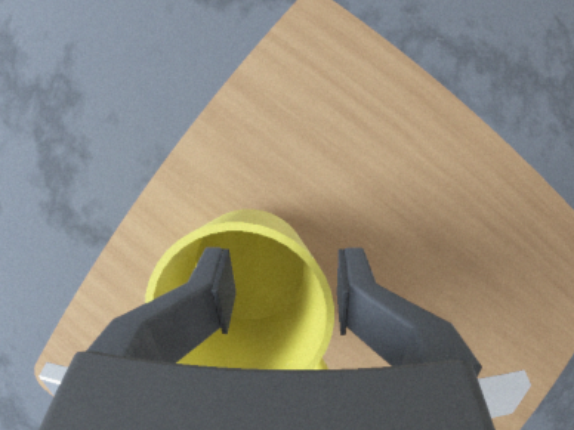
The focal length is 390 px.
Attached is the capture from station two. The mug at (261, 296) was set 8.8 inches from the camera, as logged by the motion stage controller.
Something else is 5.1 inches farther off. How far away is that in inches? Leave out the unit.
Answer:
13.9
